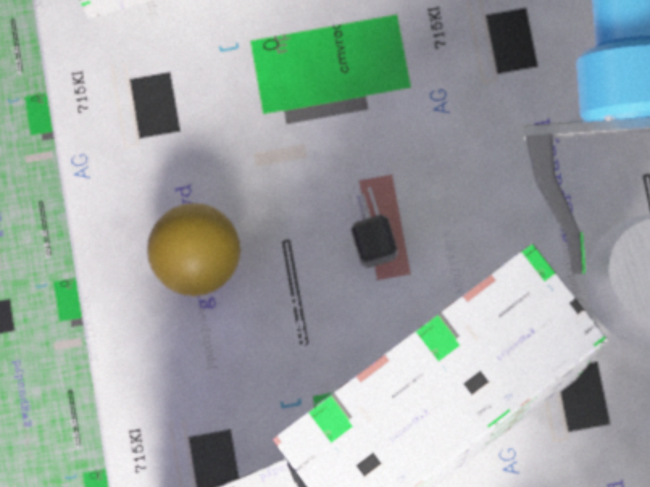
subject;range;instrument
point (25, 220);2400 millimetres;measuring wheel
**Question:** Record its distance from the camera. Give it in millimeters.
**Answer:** 2400

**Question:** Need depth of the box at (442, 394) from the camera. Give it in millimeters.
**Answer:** 1243

